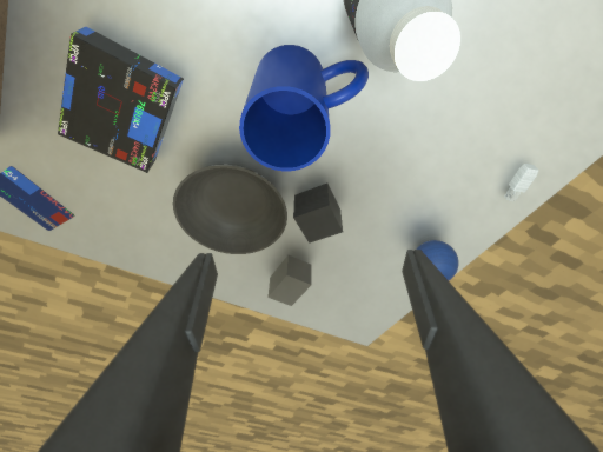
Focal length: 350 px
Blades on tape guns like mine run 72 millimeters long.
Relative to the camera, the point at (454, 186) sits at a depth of 416 millimeters.
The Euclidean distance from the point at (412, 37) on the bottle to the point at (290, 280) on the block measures 356 millimeters.
